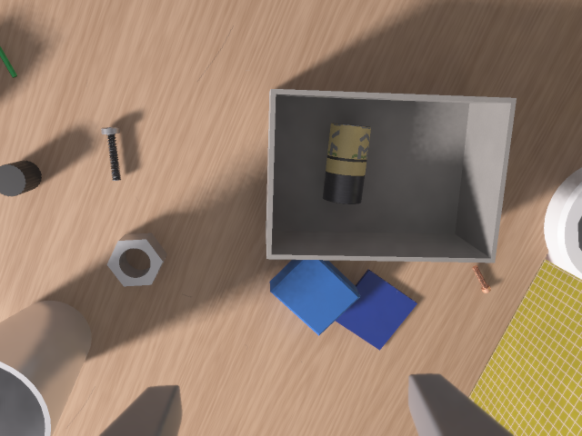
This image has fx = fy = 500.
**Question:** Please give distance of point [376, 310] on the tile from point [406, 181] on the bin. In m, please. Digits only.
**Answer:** 0.097

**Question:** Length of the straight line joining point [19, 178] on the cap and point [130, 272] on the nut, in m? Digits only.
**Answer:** 0.091

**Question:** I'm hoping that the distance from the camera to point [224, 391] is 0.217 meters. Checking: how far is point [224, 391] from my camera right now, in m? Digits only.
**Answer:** 0.378

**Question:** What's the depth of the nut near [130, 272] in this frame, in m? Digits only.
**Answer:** 0.344

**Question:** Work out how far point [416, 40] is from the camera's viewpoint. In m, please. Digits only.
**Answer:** 0.329

